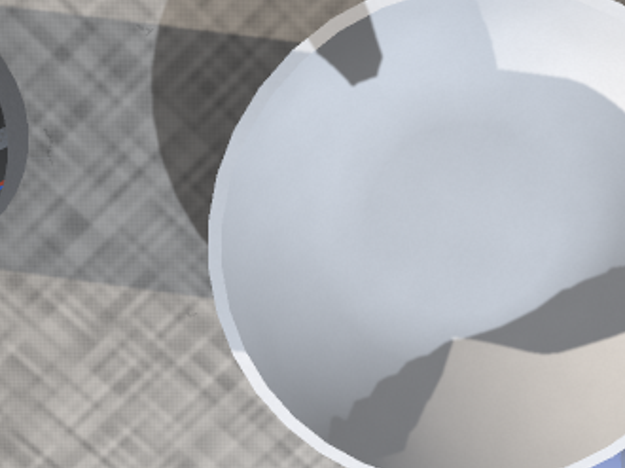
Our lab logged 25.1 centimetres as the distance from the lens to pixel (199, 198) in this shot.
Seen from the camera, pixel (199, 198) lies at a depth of 25.1 centimetres.
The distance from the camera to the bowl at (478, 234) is 24.8 centimetres.
